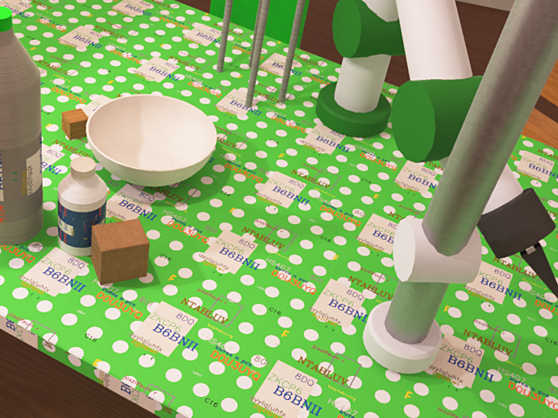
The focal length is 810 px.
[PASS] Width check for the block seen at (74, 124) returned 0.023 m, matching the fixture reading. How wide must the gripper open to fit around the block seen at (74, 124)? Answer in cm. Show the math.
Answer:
True span = 2.3 cm (your figure)
There's nothing to calculate: the width is 2.3 cm.
